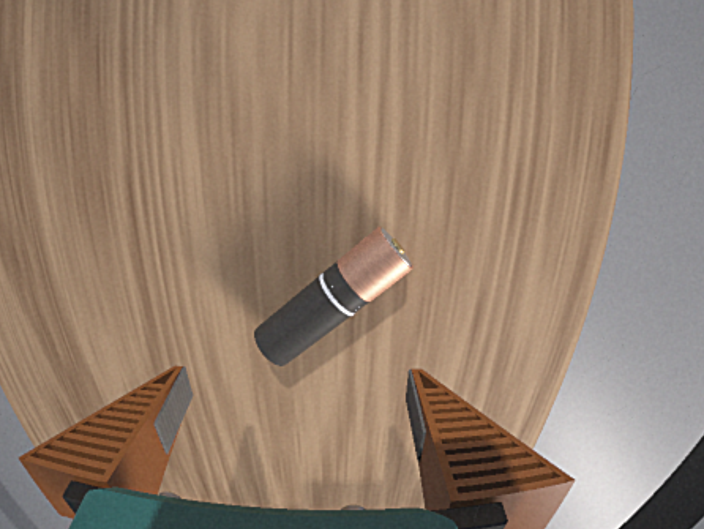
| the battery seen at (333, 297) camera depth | 14.9 cm |
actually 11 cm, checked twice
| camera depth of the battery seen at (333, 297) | 11 cm |
